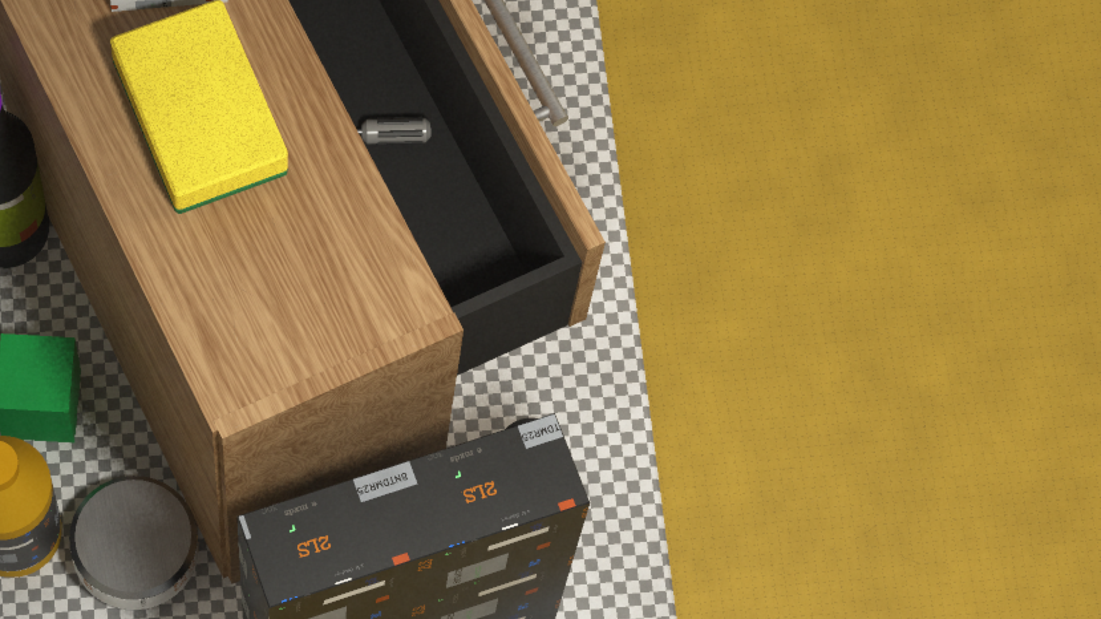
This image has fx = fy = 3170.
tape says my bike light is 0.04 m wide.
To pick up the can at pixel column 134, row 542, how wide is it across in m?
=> roughly 0.08 m
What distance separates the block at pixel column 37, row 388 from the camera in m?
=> roughly 2.1 m
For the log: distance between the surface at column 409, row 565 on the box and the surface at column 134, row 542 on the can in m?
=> roughly 0.31 m
